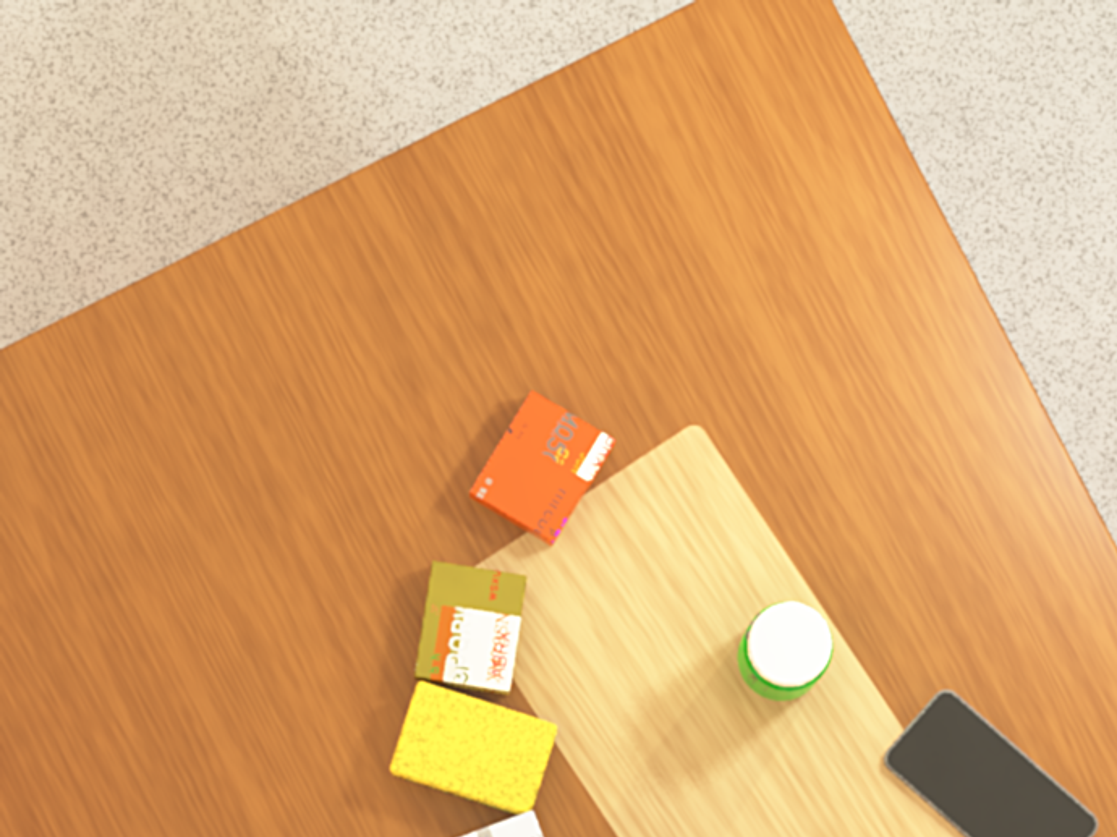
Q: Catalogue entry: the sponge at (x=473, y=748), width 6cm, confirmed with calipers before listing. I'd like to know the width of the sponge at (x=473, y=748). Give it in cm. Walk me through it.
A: Actual size ≈ 6.0 cm (as stated)
There's nothing to calculate: the width is 6.0 cm.
